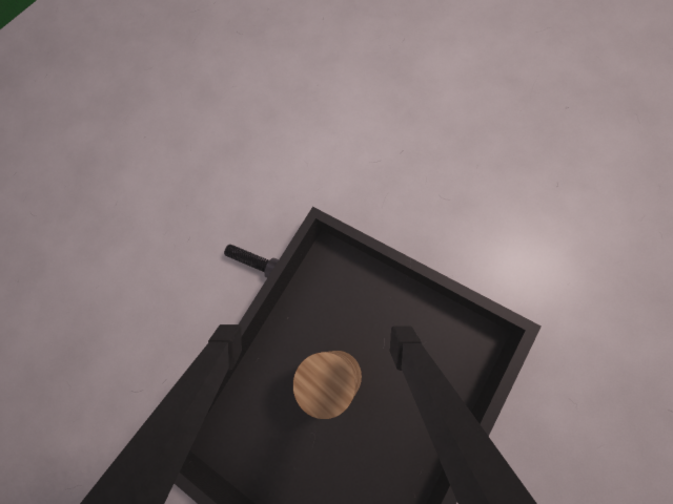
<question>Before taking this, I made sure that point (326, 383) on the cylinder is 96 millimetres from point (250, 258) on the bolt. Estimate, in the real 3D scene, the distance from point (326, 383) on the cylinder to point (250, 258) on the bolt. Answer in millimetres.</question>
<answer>96 millimetres</answer>
